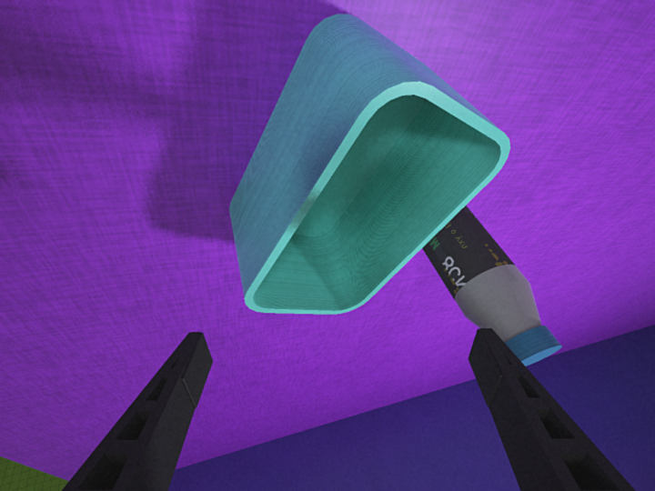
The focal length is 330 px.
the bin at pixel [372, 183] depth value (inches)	8.7
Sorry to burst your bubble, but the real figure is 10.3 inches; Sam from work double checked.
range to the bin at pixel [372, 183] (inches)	10.3
